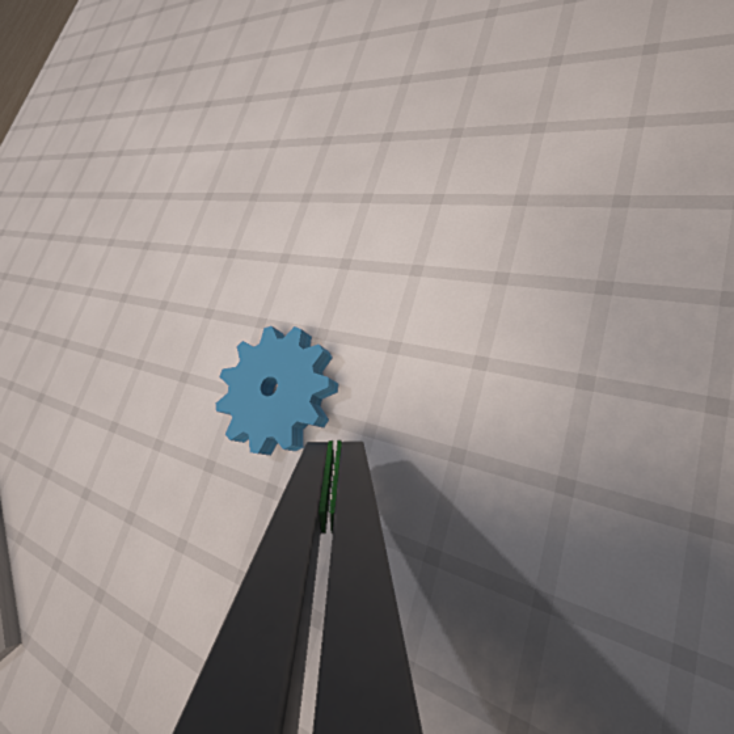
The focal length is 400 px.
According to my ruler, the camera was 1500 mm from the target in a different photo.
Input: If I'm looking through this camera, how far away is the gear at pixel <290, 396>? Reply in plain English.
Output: About 140 mm.
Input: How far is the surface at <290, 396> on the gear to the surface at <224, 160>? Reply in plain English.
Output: My estimate is 141 mm.
